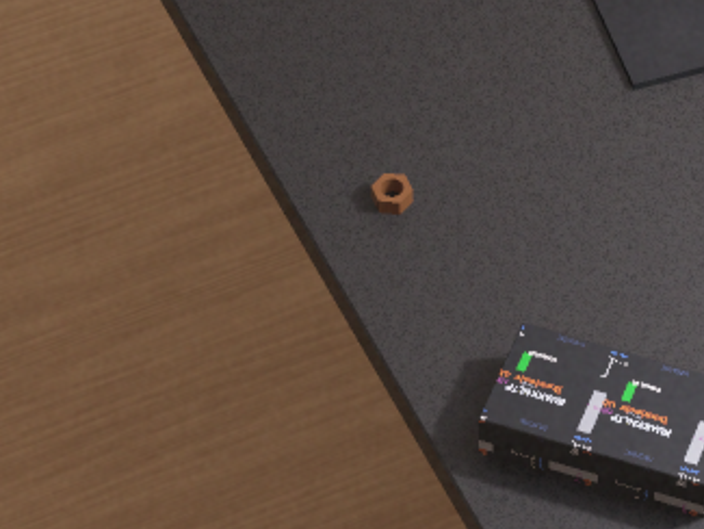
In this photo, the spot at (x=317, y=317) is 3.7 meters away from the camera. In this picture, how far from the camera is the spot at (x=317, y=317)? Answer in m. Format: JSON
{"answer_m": 3.7}
